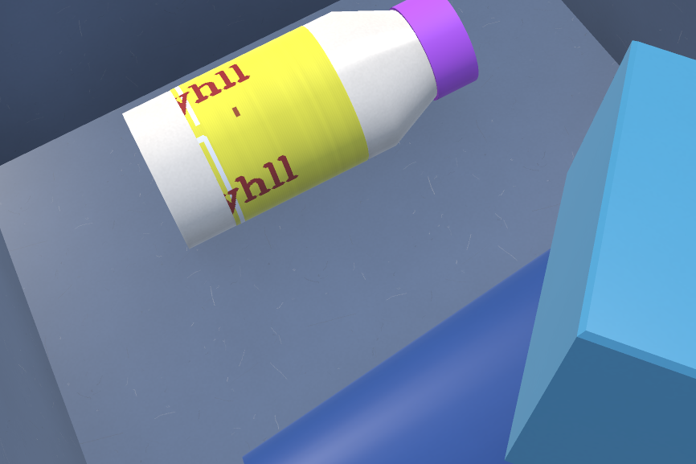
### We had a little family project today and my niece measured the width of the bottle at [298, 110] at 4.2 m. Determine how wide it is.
Roughly 4.2 cm. The 4.2 m figure must have the wrong number or unit.

